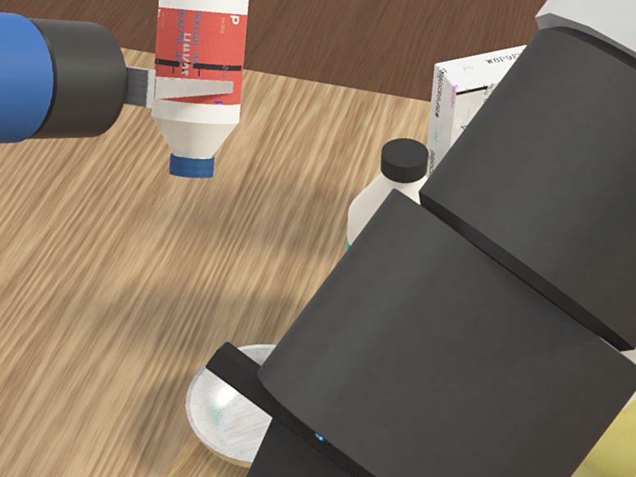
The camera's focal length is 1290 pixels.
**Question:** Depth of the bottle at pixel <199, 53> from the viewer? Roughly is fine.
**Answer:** Somewhere near 33 inches.

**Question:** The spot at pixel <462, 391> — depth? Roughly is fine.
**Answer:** 12 inches from the camera.

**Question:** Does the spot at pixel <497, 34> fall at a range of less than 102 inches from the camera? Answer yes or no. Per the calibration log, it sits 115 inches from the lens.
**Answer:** No.

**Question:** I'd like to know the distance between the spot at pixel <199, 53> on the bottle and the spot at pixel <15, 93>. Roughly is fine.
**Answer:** It comes to 6 inches.

